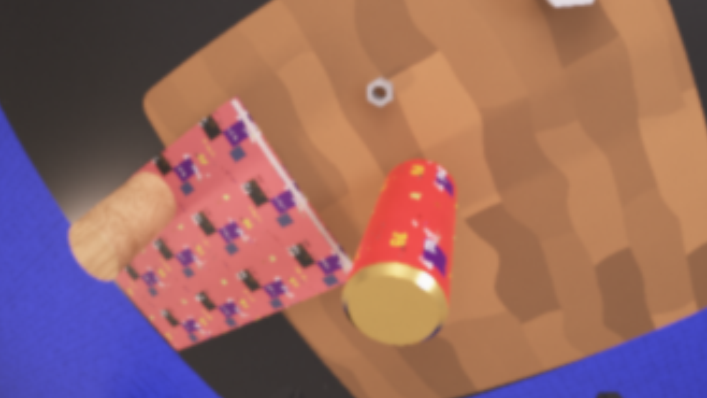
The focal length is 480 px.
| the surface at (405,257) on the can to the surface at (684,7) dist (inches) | 9.6 |
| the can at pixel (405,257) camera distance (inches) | 8.8 |
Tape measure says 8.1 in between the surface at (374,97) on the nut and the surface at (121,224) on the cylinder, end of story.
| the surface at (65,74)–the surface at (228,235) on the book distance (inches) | 8.5 |
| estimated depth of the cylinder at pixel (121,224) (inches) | 12.8 |
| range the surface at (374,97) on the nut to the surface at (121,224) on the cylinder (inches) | 8.1 |
